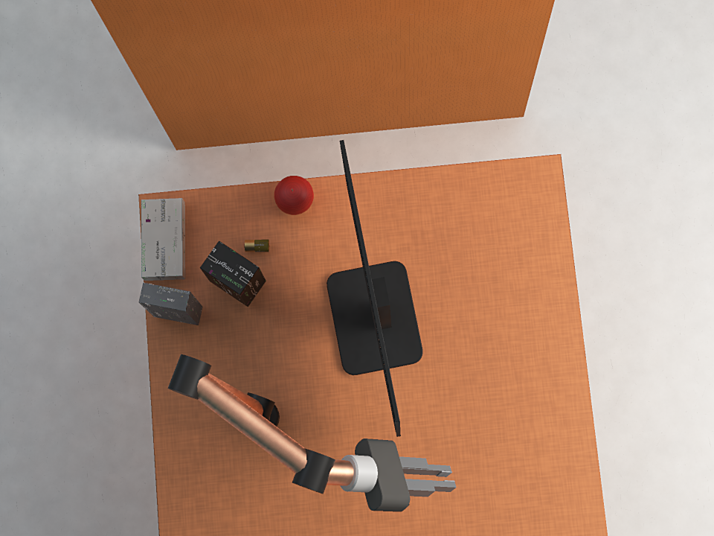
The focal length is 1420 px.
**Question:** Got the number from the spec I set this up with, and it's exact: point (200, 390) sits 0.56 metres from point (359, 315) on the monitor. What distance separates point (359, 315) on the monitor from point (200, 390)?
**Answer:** 0.56 metres.

